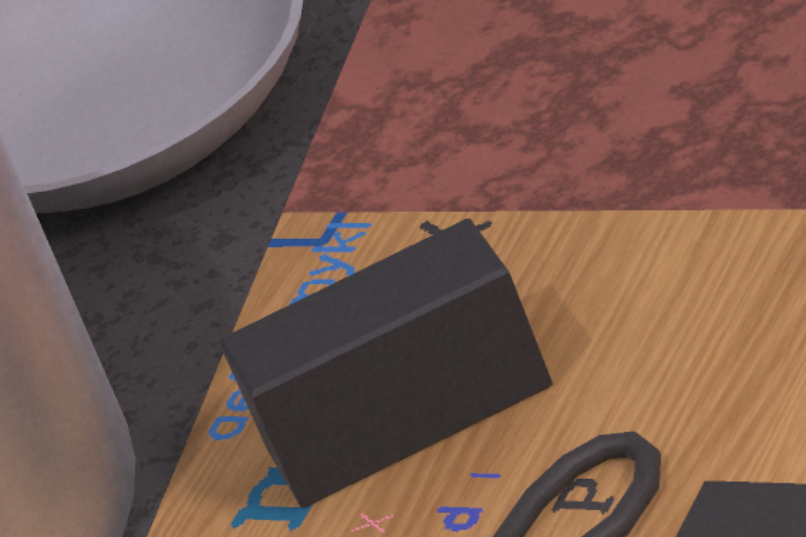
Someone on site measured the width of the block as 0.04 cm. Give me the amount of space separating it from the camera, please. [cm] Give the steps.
0.04 cm can't be right, so I'll go by the picture.
True span ≈ 4.0 cm
Endpoints: (347, 278), (429, 445)
Span in pixels = sqrt((429 - 347)^2 + (445 - 278)^2) = 186 px
Focal length ≈ 4080 px
Distance = focal length * true span / span in pixels = 4080 * 4.0 / 186 = 87.7 cm
